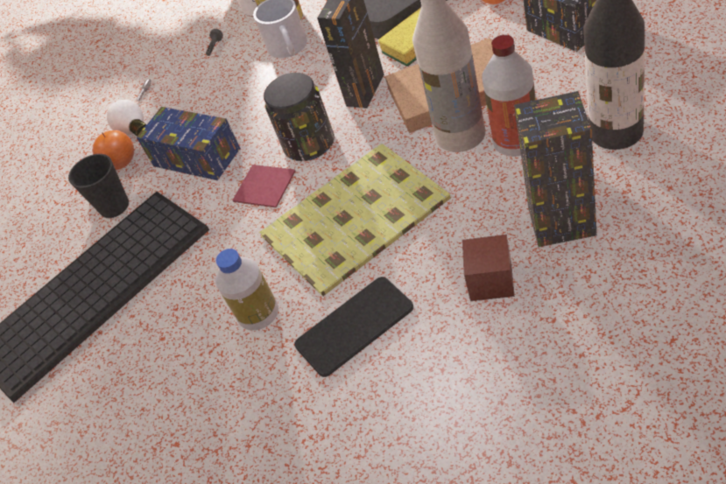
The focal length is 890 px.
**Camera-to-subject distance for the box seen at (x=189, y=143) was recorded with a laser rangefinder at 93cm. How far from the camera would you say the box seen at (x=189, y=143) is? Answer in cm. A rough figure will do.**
In camera coordinates, the box seen at (x=189, y=143) has a depth of 93cm.

